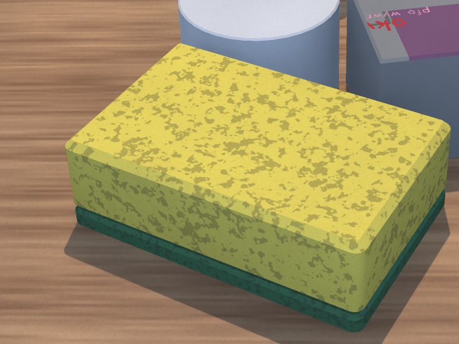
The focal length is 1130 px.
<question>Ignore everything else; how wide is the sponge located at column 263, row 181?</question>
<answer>0.061 m</answer>
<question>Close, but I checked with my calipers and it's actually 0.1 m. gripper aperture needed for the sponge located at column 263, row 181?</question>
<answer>0.1 m</answer>
